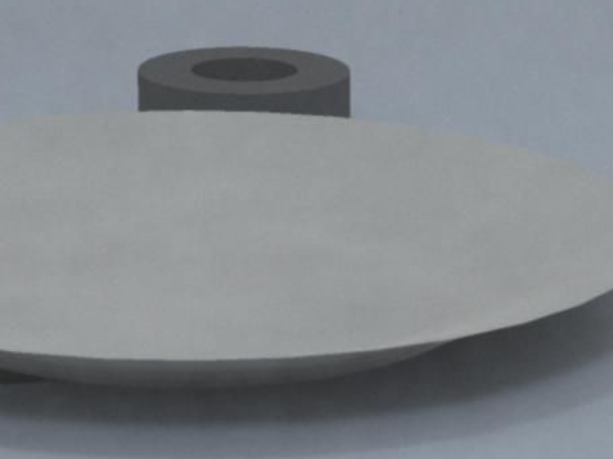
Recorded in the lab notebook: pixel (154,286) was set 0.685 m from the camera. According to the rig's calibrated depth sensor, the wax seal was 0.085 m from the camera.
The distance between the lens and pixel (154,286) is 0.685 m.
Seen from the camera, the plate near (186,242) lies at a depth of 0.714 m.
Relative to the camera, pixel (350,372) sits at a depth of 0.64 m.
